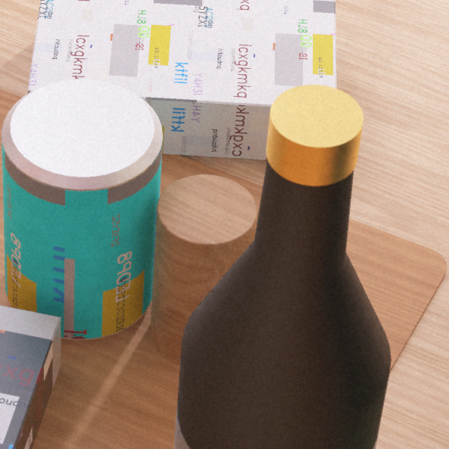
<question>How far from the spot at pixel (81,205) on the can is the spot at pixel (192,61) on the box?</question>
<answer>~7 inches</answer>
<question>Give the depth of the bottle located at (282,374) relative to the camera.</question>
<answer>~28 inches</answer>
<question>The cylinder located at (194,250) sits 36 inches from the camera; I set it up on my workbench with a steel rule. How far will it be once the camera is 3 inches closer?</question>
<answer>33 inches</answer>
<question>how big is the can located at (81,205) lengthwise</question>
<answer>~5 inches</answer>
